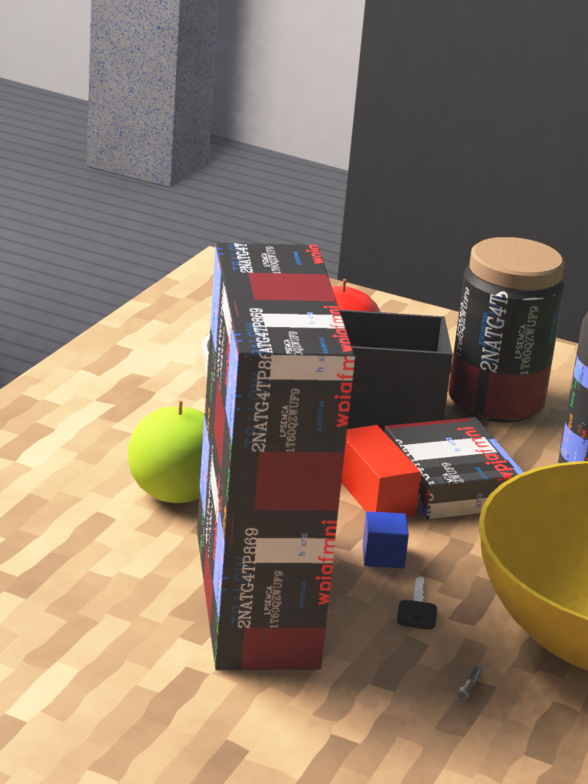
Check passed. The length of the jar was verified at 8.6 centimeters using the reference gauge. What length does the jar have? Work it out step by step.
Real size = 8.6 cm, as given
So the length is 8.6 cm.
